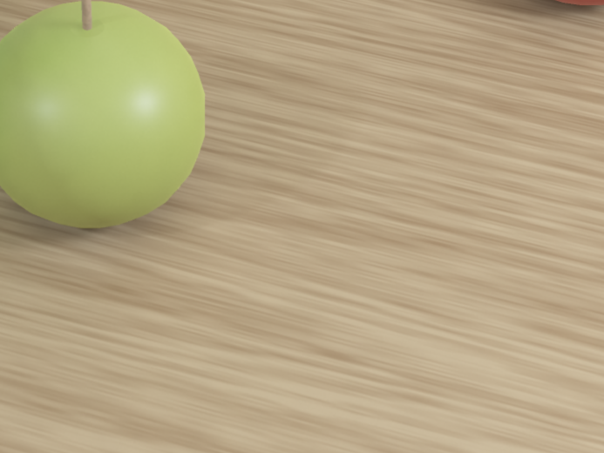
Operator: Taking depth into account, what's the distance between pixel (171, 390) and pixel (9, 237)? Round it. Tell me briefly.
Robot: In the real scene, pixel (171, 390) and pixel (9, 237) are separated by 0.07 m, point to point.
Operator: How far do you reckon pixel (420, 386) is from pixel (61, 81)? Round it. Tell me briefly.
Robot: A straight line from pixel (420, 386) to pixel (61, 81) would be 0.12 m long.
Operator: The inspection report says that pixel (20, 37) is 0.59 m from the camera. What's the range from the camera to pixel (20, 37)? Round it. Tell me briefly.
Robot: Pixel (20, 37) is at a depth of 0.59 m.
